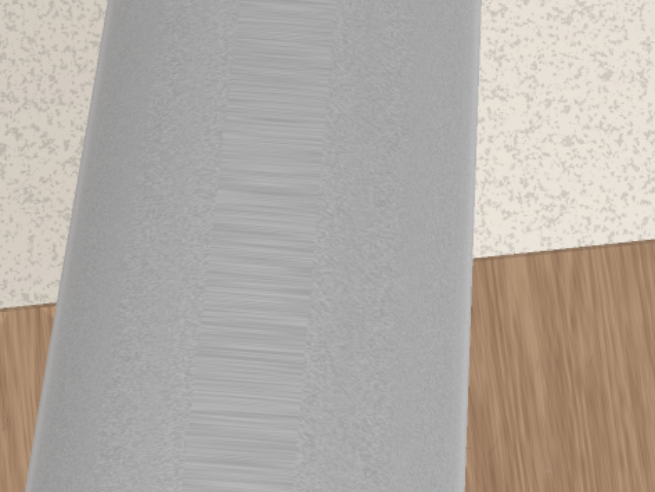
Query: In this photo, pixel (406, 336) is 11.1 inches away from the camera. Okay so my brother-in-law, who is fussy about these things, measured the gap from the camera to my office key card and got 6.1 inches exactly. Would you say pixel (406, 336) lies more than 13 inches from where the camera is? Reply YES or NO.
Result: NO
